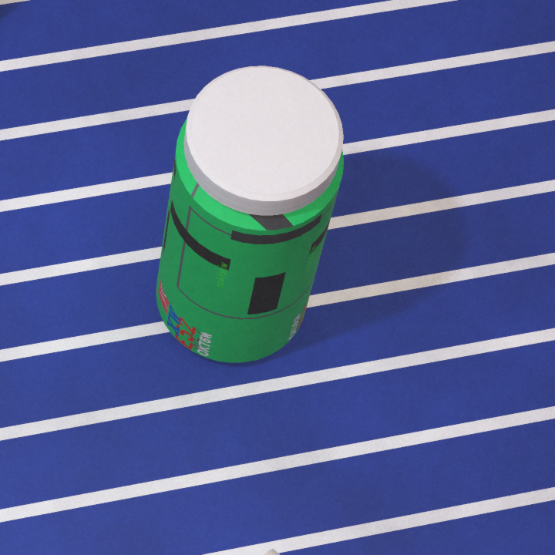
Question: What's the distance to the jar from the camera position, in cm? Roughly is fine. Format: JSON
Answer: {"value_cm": 89}

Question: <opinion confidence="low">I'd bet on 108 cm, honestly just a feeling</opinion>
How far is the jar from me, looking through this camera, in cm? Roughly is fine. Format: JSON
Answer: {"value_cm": 89}

